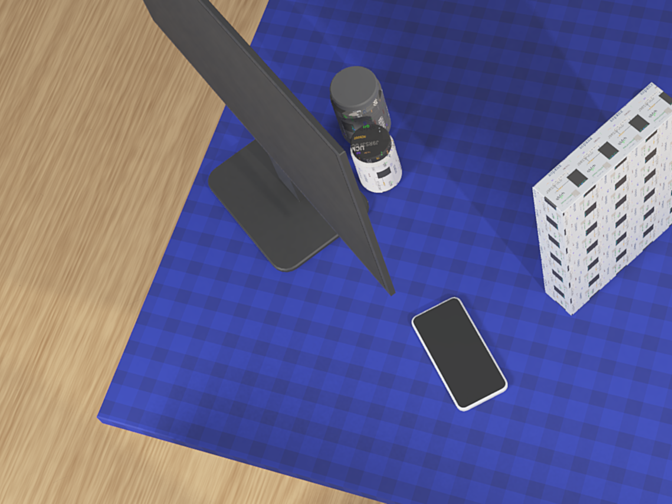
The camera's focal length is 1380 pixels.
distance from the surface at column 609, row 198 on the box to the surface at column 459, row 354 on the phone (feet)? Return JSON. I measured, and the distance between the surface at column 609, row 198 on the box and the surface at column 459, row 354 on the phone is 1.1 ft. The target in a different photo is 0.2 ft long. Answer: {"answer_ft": 1.1}
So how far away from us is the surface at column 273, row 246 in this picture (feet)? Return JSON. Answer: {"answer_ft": 6.7}
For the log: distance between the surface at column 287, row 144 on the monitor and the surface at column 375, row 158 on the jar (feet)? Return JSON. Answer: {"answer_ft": 0.8}
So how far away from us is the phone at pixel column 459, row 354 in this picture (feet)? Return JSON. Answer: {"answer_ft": 6.3}
